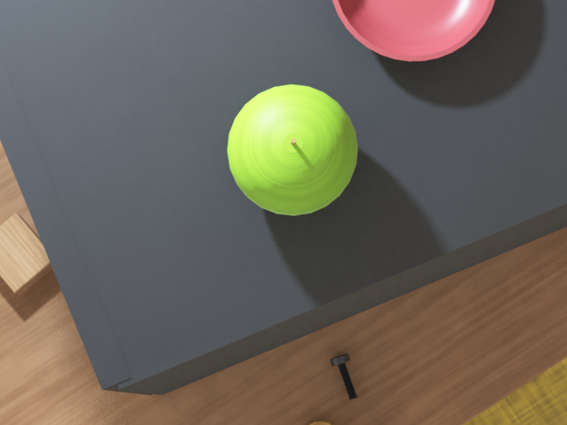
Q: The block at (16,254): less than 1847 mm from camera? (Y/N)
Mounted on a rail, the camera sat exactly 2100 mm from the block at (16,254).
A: N
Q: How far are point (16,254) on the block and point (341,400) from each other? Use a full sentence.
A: In the real scene, point (16,254) on the block and point (341,400) are separated by 343 mm, point to point.
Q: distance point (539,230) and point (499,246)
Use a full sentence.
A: In the real scene, point (539,230) and point (499,246) are separated by 40 mm, point to point.
